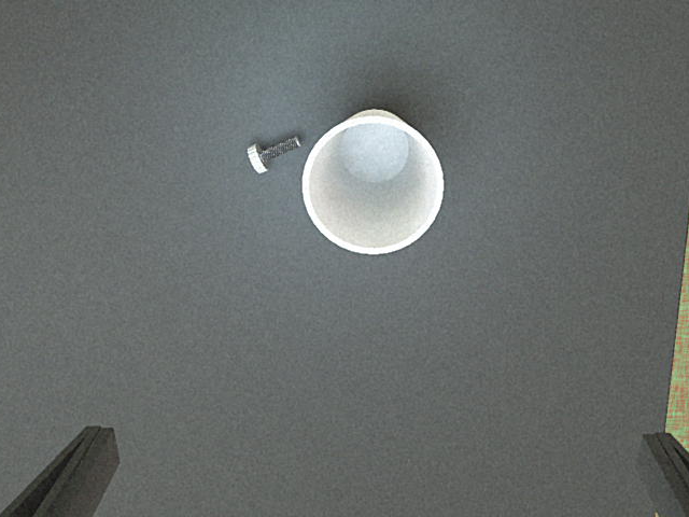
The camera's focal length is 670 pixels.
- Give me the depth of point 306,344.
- 20.3 inches.
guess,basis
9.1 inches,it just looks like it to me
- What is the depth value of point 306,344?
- 20.3 inches.
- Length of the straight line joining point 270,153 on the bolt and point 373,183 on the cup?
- 2.8 inches.
